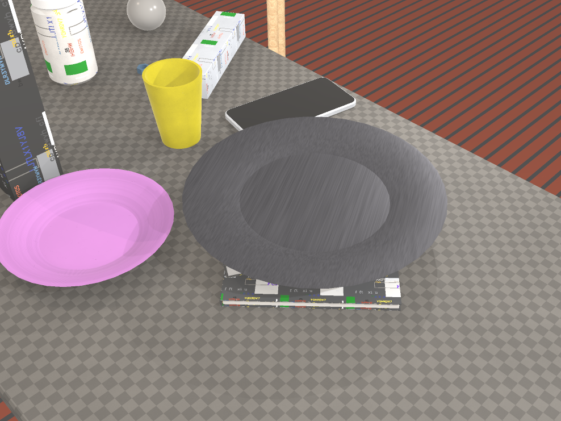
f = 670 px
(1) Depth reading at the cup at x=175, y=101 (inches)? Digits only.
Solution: 29.8
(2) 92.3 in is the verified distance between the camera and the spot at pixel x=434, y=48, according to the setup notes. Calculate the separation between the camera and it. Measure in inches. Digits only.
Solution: 92.3
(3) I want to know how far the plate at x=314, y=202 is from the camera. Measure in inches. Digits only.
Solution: 27
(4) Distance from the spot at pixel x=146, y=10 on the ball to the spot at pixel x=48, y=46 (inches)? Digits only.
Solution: 7
